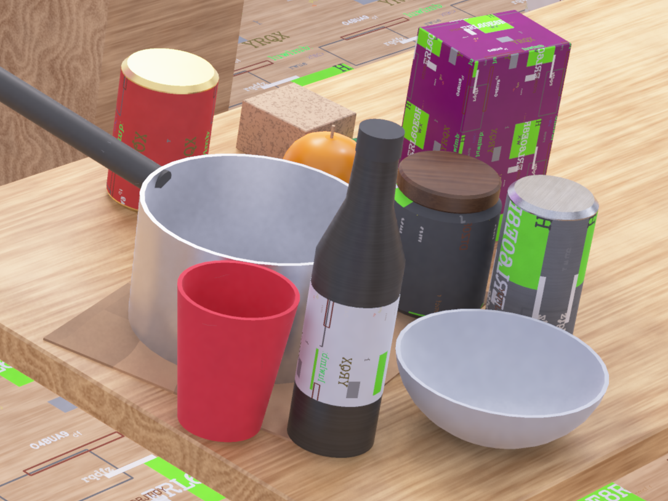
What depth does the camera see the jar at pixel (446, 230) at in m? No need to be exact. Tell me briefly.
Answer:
Depth: 2.3 metres.
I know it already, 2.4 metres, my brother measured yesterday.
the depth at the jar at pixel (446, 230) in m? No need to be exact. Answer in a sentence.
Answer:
No need to estimate: it's 2.4 metres.
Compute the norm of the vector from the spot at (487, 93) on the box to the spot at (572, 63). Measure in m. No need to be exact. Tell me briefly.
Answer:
0.5 metres
